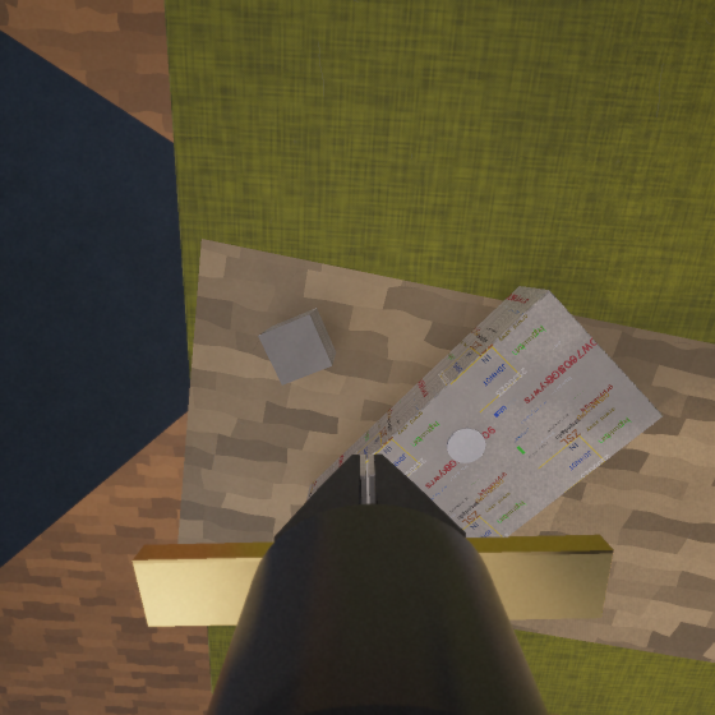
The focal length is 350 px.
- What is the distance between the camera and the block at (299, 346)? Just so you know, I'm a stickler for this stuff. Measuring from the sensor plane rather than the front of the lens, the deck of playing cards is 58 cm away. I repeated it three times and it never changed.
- 19.7 cm
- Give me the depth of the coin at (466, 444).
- 20.4 cm
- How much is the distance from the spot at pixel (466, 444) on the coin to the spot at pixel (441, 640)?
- 16.4 cm
